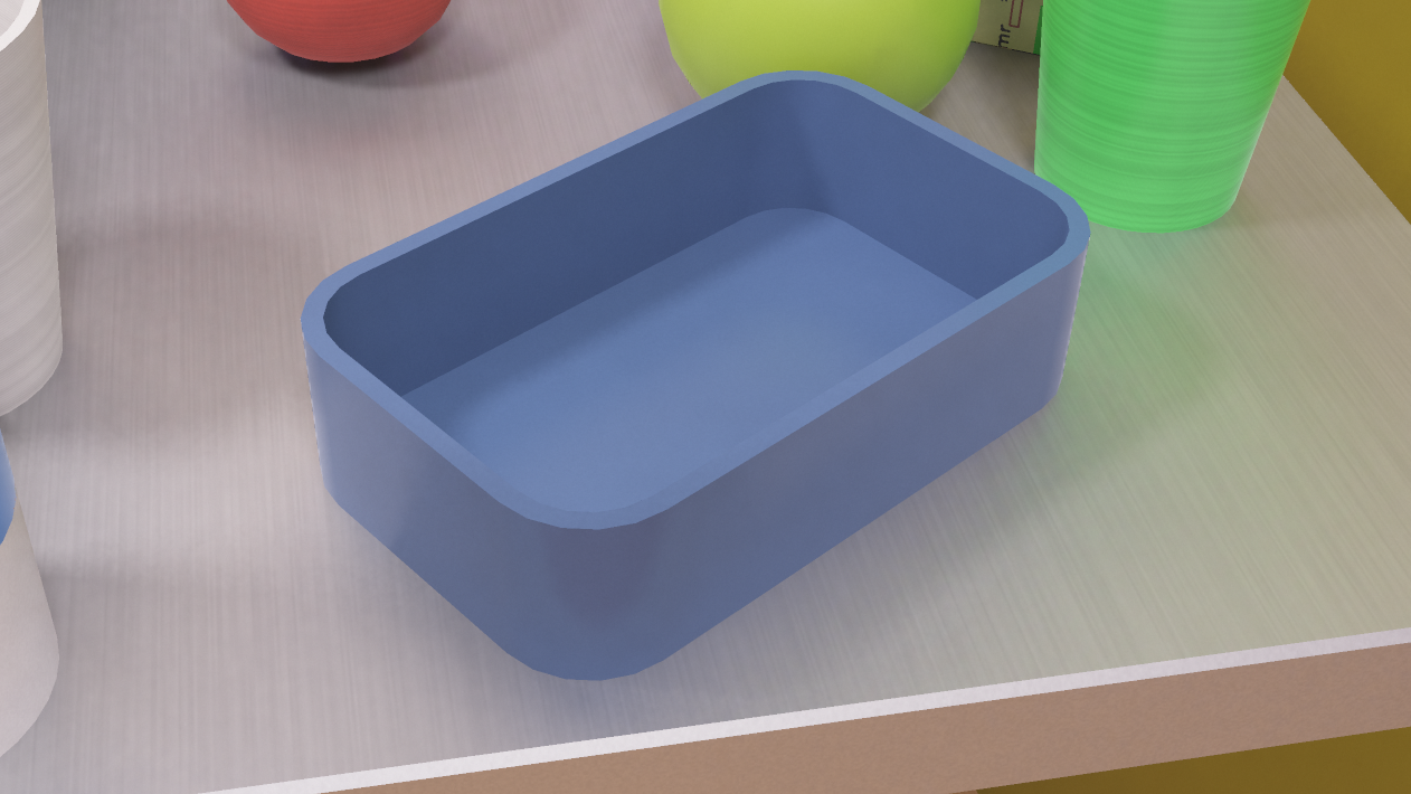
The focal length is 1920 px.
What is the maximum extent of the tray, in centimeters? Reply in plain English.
About 16.4 cm.
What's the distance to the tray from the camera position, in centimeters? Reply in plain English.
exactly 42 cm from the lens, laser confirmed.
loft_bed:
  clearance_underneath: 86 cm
Based on your figure, 42 cm.
